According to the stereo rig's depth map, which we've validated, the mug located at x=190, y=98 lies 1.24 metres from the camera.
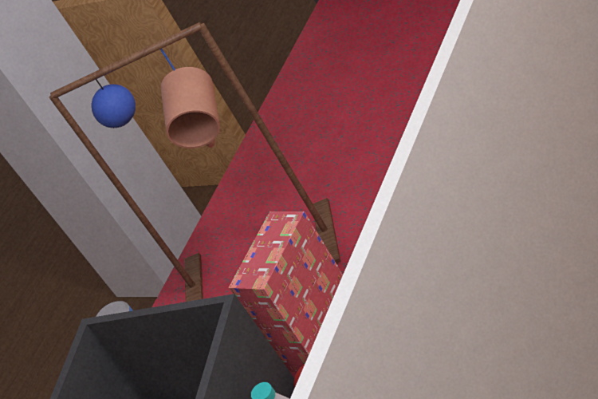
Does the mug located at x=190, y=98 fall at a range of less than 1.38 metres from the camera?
yep
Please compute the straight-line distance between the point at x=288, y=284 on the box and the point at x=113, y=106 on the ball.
0.28 metres
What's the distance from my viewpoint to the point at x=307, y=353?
1.25 metres
